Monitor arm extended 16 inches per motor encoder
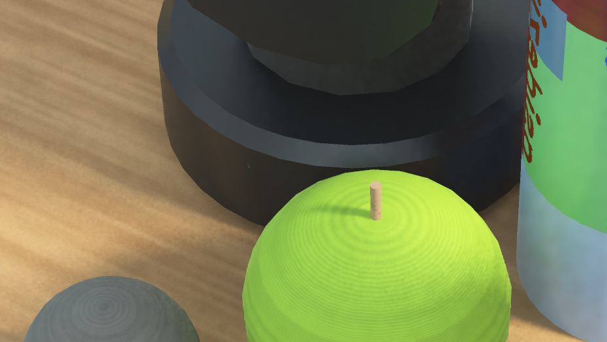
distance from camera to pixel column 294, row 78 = 22.9 inches
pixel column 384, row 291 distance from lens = 20.1 inches
